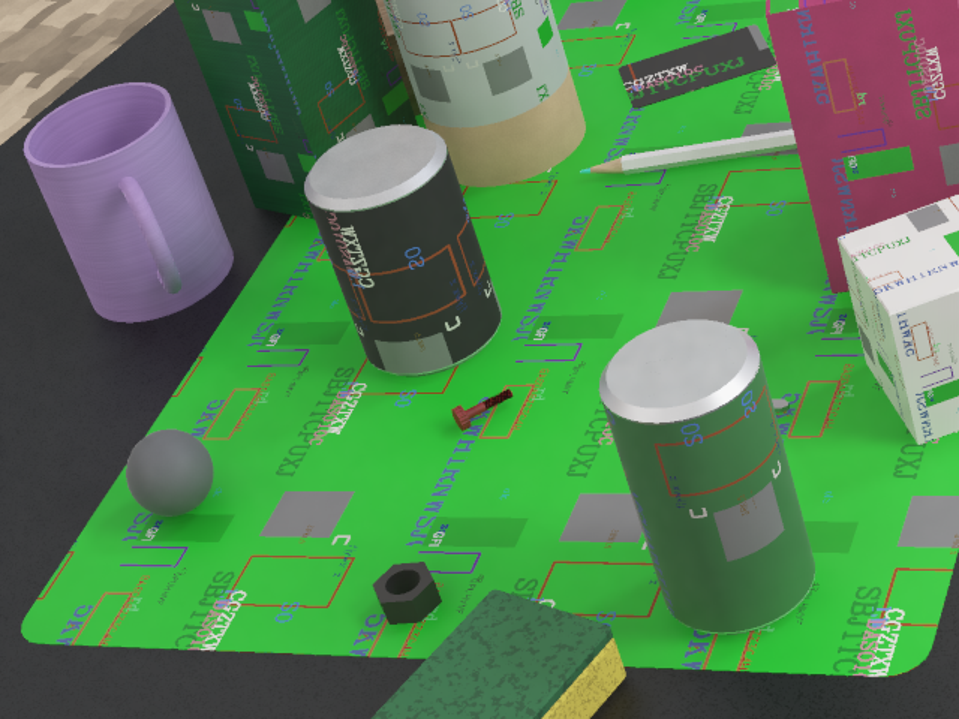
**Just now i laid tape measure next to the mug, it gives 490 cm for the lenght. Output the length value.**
It looks closer to 13.4 cm, so I'd double-check that 490 cm.

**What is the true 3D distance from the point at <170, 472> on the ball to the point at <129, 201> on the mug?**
18.8 cm

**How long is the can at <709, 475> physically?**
13.2 cm

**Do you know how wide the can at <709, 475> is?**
6.4 cm

